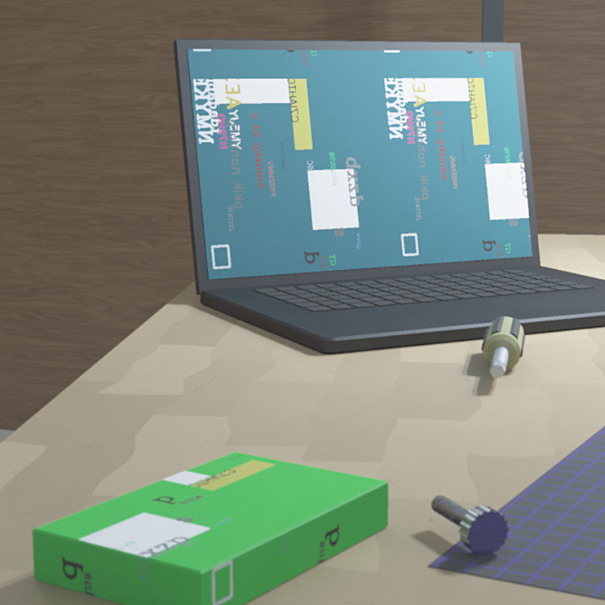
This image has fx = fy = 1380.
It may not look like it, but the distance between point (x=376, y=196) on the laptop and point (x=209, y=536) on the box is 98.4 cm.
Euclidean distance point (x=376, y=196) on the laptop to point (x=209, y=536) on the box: 98.4 cm
